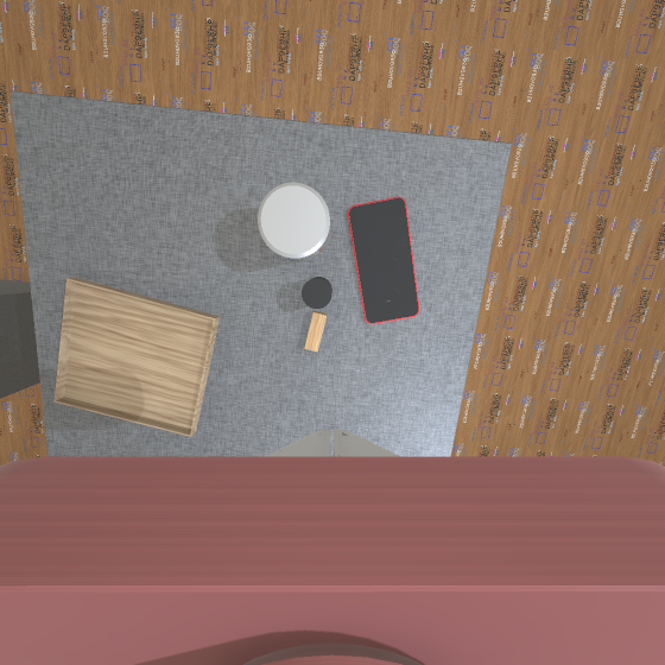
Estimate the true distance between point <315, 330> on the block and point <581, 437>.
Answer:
1701 mm
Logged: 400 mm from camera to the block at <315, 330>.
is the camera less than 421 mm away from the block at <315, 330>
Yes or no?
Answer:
yes
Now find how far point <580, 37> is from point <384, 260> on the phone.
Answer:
1382 mm
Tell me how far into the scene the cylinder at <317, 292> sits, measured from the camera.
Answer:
355 mm
